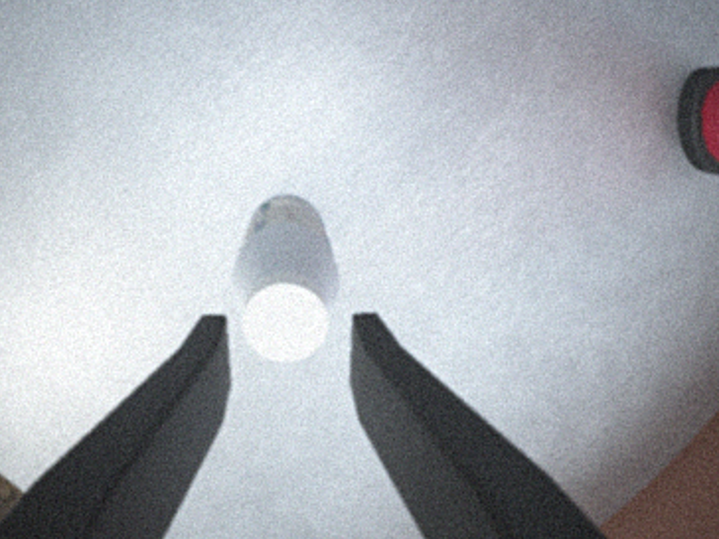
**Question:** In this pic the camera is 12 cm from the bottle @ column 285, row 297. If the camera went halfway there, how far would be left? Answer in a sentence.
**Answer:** It works out to 6 cm.

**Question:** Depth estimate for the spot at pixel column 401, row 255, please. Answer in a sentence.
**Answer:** The range from the camera to the spot at pixel column 401, row 255 is 23.2 cm.

